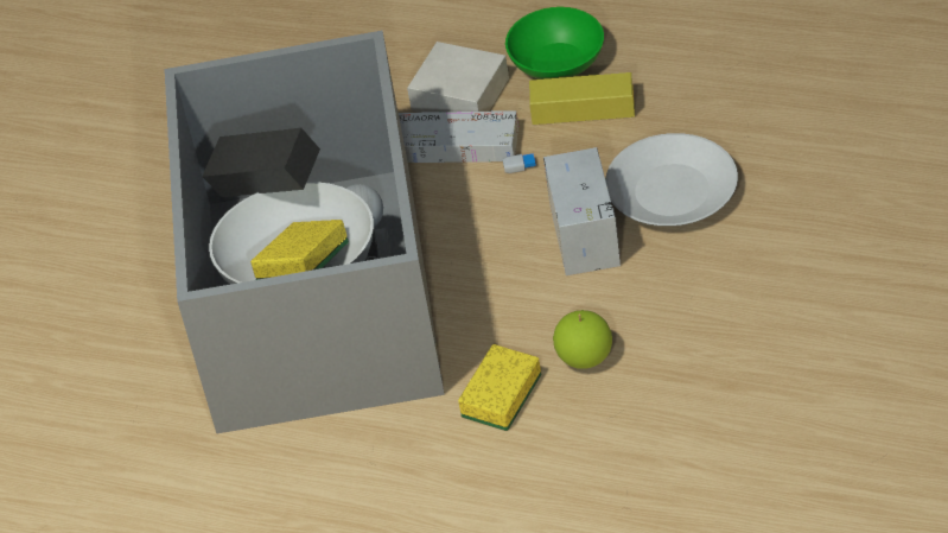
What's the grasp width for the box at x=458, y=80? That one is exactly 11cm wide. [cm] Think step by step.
Physical span = 11.0 cm, as given
Answer: 11.0 cm
